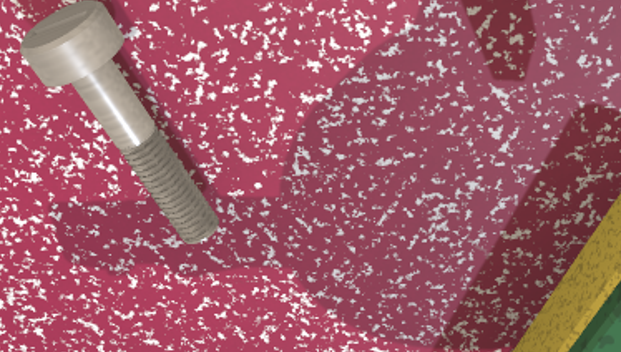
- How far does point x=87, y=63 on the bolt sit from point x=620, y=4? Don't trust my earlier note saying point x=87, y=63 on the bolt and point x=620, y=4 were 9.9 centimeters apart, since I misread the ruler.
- Roughly 8.6 centimeters
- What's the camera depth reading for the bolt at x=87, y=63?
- Roughly 15.3 centimeters
